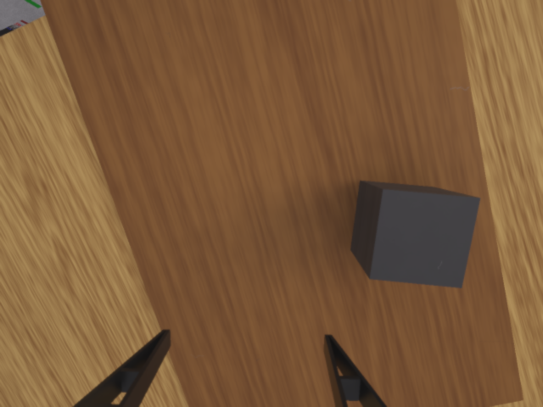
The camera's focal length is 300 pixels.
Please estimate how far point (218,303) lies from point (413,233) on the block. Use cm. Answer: 11.9 cm
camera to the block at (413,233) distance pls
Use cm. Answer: 13.1 cm
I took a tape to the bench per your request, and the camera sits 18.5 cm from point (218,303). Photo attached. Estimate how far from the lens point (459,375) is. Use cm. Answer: 18.6 cm
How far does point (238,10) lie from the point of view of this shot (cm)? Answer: 15.7 cm
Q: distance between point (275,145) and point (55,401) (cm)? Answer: 22.6 cm
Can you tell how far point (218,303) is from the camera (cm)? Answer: 18.5 cm
